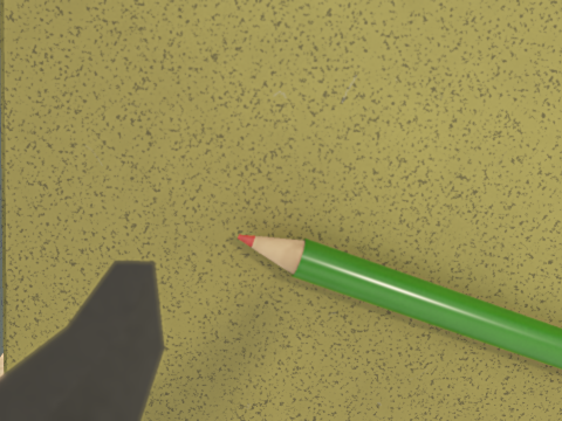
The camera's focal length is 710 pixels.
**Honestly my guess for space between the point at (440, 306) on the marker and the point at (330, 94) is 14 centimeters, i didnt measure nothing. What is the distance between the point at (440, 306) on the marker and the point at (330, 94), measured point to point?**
7.7 centimeters

